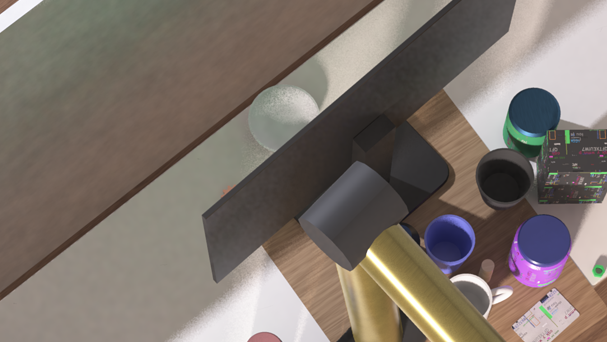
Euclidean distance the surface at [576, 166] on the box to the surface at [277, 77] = 99 cm
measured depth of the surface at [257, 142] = 328 cm
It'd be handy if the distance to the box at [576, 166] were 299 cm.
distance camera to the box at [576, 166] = 310 cm
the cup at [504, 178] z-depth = 326 cm
